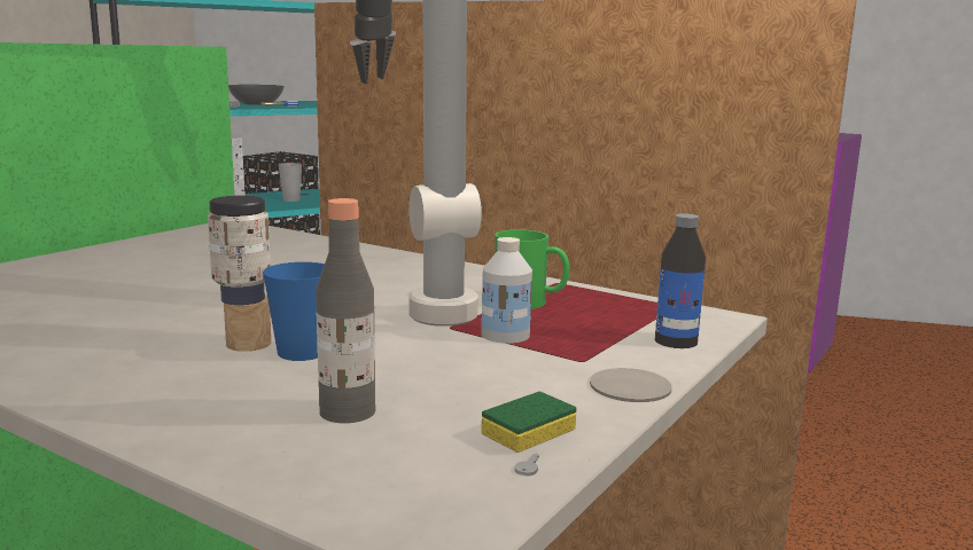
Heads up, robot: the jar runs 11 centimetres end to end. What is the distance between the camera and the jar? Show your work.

Real size = 11.0 cm (from the question)
Endpoints: (237, 197), (241, 286)
Apparent size = √((241 - 237)² + (286 - 197)²) = 89 px
Focal length ≈ 840 px
Distance = focal length × real size / apparent size = 840 × 11.0 / 89 = 103.8 cm
